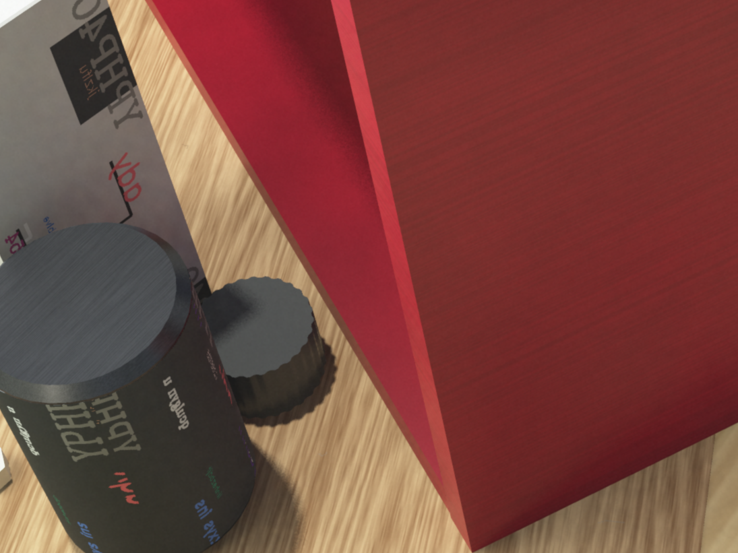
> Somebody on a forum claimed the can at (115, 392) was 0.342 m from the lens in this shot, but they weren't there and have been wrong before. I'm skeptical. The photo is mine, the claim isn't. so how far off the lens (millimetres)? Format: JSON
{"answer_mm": 572}
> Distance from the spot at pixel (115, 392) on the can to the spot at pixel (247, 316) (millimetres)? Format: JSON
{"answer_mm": 121}
